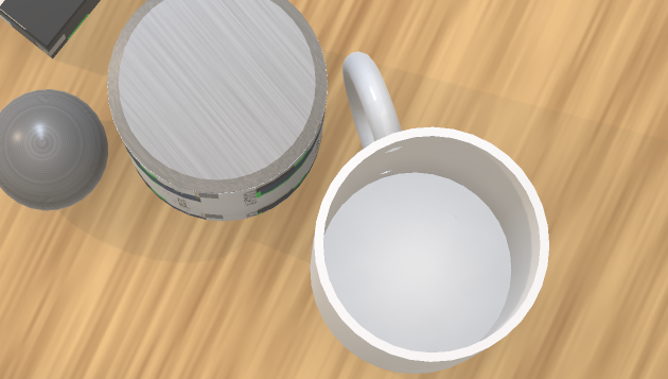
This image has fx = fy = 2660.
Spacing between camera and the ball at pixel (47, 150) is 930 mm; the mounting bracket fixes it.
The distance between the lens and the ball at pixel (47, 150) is 930 mm.
